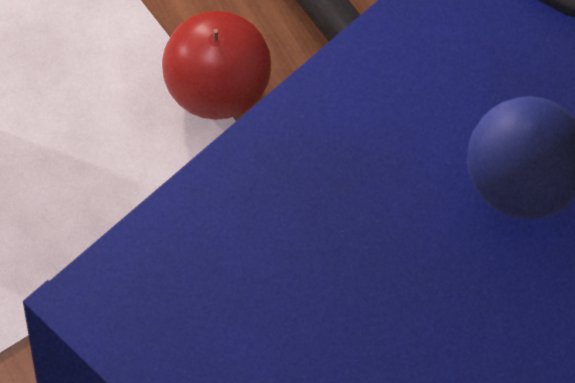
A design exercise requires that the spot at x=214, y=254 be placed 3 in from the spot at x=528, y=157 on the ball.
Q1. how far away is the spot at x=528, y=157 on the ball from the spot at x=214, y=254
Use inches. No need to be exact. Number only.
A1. 4

